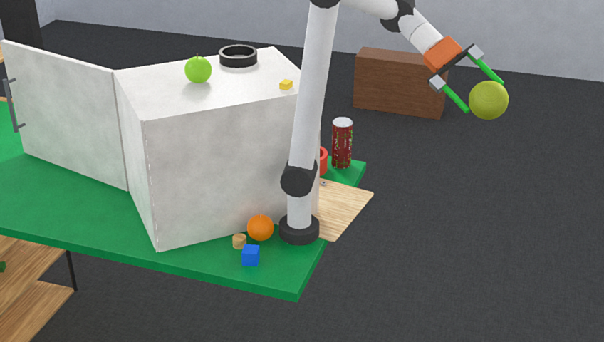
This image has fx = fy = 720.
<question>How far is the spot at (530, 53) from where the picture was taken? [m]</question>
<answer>4.85</answer>
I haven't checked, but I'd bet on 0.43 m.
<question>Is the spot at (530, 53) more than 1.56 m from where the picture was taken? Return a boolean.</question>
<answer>True</answer>
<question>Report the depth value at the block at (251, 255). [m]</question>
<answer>1.55</answer>
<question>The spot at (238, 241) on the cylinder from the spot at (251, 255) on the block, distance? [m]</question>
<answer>0.07</answer>
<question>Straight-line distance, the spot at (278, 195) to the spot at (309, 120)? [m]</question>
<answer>0.25</answer>
